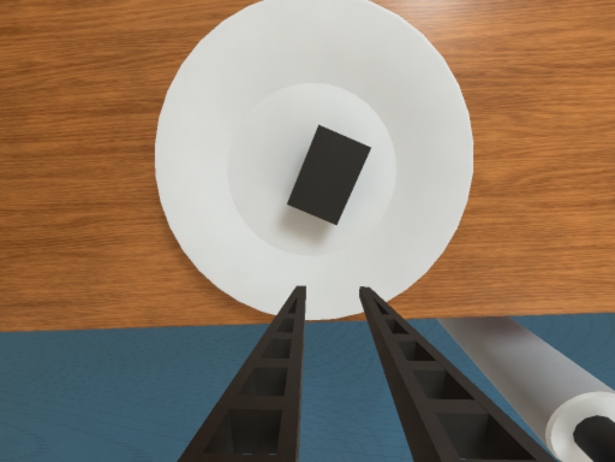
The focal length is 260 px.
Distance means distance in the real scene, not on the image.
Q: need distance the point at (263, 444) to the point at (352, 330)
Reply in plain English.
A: Around 110 centimetres, point to point.
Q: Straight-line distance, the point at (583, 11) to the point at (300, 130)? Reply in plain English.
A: About 25 centimetres apart.
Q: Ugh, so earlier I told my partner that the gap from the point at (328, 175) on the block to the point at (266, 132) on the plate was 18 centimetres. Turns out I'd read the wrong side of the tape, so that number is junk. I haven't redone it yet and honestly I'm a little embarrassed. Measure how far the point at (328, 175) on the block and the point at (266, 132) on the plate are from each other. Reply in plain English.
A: About 7 centimetres, straight-line.
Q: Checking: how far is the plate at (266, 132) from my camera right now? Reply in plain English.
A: I'd say 24 centimetres.
